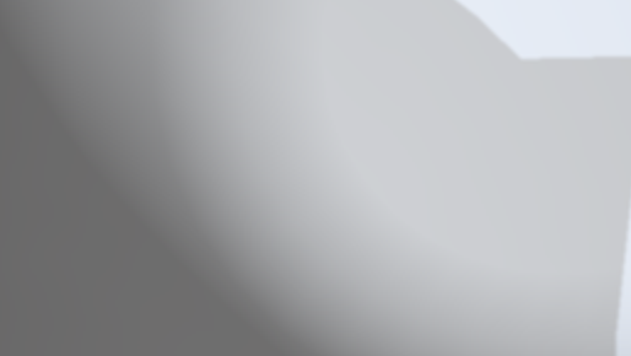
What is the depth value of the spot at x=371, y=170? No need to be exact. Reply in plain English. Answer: About 0.16 metres from the camera.
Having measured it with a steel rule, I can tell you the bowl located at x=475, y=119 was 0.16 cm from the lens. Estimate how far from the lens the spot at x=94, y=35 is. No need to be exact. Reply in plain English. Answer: I'd say 0.14 metres.
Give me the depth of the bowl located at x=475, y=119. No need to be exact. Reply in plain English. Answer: That 0.16 cm doesn't fit this picture. I'd estimate 0.16 metres.
